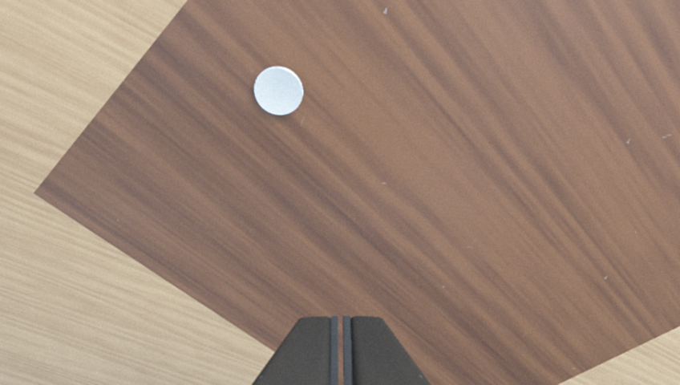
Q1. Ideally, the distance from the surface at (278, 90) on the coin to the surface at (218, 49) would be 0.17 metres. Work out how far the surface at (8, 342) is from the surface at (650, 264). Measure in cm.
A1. 34.8 centimetres

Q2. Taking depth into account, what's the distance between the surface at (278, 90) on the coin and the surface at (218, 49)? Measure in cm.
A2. 2.6 centimetres

